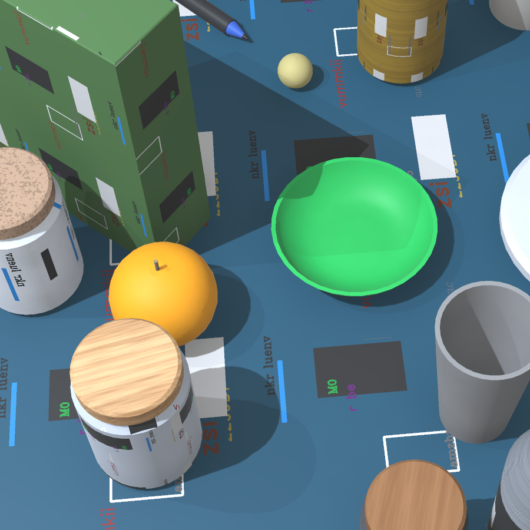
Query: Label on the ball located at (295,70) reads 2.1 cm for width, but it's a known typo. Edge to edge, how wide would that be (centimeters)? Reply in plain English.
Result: Close to 2.6 cm.
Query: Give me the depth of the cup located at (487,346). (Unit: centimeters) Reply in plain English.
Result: Roughly 82.2 cm.
